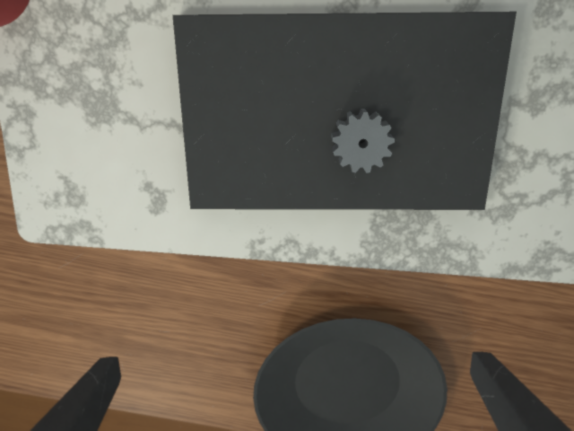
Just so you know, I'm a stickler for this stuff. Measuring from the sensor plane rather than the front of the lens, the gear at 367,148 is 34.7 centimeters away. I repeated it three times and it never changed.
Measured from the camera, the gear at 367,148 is 34.7 centimeters away.
